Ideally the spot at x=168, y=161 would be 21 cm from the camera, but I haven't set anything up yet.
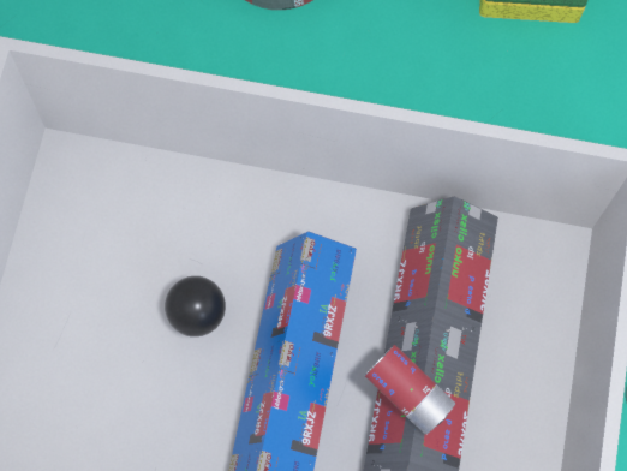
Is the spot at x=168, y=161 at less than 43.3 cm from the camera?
No
